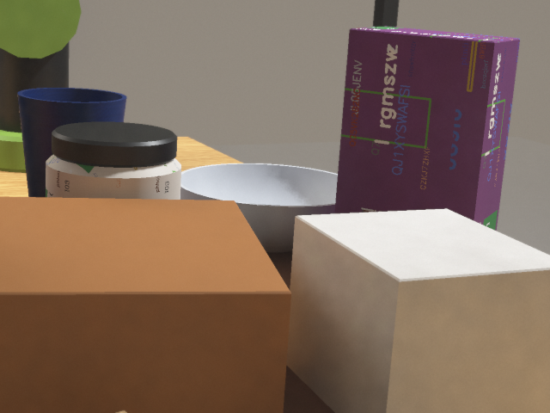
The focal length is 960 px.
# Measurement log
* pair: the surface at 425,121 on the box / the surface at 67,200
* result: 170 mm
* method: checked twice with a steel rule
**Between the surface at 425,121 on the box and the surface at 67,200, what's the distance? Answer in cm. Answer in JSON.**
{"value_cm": 17}

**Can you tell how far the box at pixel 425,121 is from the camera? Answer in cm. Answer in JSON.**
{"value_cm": 45.2}

